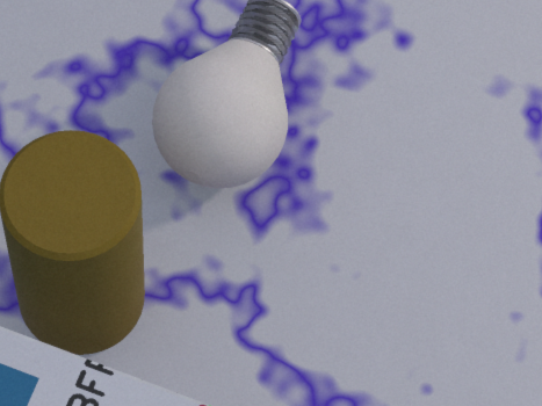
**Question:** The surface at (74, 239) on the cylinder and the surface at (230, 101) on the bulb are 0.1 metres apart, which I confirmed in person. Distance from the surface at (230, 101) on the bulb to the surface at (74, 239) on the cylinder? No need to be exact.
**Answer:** 0.1 metres.

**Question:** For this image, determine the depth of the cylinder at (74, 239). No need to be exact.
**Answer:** About 0.62 metres.

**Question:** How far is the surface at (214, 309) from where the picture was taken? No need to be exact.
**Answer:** About 0.71 metres.

